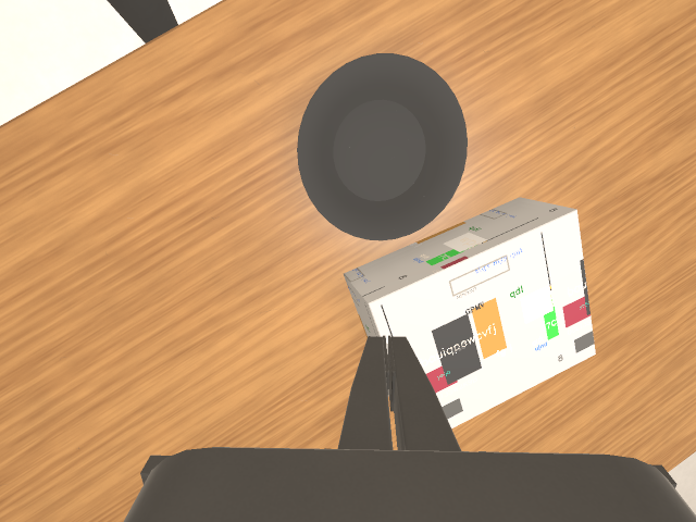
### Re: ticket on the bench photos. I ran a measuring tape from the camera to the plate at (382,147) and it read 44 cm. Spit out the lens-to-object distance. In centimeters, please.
The depth is 44 cm.

